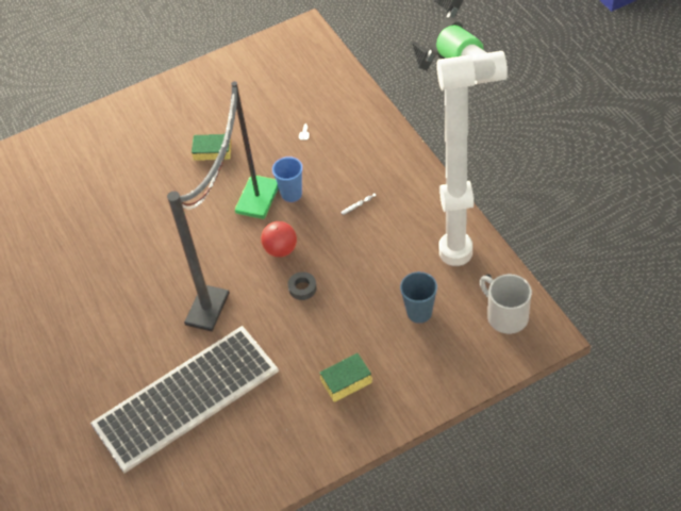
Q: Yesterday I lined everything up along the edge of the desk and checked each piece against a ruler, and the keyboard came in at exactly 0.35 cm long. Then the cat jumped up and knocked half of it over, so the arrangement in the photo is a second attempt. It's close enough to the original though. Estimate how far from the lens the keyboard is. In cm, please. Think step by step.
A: 0.35 cm can't be right, so I'll go by the picture.
True span: about 35.5 cm
Edge pixels: (108, 447), (259, 347)
Span in pixels = sqrt((259 - 108)^2 + (447 - 347)^2) = 181 px
Focal length: about 1130 px
Distance = focal length * true span / span in pixels = 1130 * 35.5 / 181 = 221.6 cm
